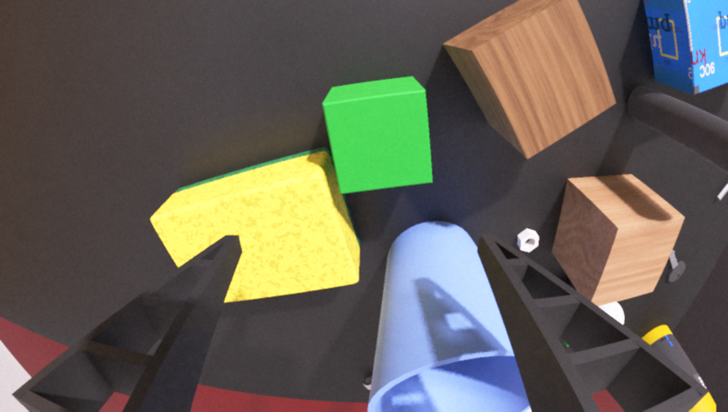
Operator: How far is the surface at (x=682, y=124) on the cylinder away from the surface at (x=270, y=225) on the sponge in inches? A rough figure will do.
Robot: Measured point to point, the surface at (x=682, y=124) on the cylinder and the surface at (x=270, y=225) on the sponge are 9 inches apart.
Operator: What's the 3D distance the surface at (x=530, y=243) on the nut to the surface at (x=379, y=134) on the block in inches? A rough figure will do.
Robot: The distance from the surface at (x=530, y=243) on the nut to the surface at (x=379, y=134) on the block is 5 inches.
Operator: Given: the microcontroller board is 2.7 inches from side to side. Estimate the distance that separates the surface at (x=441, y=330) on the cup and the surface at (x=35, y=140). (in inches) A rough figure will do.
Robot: Taking depth into account, the surface at (x=441, y=330) on the cup and the surface at (x=35, y=140) are 12 inches apart.
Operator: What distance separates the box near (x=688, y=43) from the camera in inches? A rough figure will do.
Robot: The range from the camera to the box near (x=688, y=43) is 4 inches.
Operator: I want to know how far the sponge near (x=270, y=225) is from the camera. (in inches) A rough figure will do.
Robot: Seen from the camera, the sponge near (x=270, y=225) lies at a depth of 6 inches.
